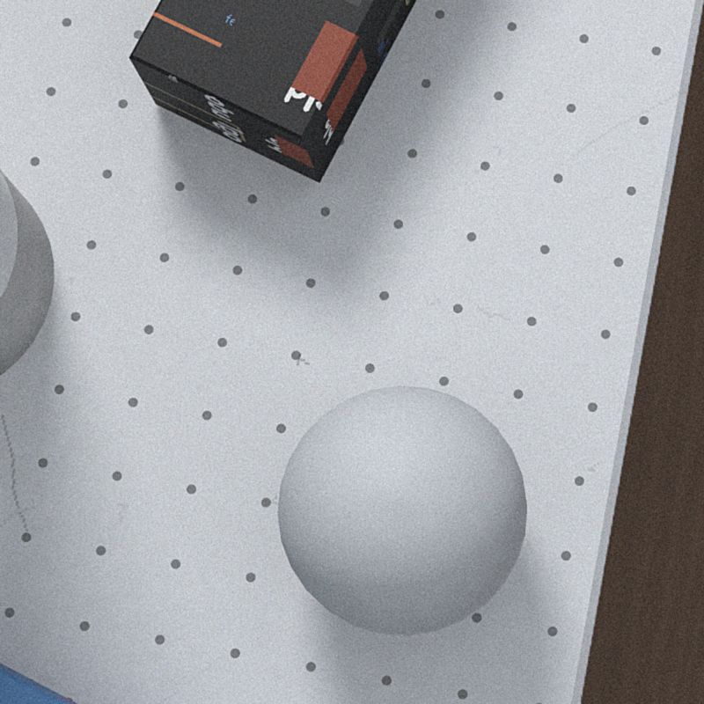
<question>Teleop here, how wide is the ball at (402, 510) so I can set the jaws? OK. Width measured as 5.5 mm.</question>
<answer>It looks closer to 5.5 cm, so I'd double-check that 5.5 mm.</answer>
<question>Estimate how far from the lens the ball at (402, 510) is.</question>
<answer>52.5 cm, roughly.</answer>
